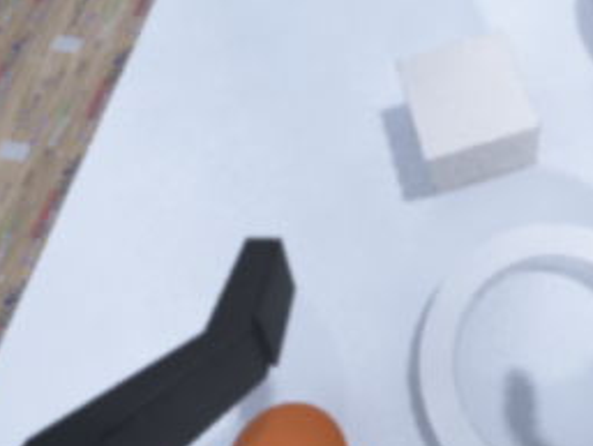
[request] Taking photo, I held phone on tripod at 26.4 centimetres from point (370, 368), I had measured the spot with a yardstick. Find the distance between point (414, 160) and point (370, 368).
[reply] roughly 8.9 centimetres
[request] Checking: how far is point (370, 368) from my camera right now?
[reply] 26.4 centimetres
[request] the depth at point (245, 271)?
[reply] roughly 11.5 centimetres
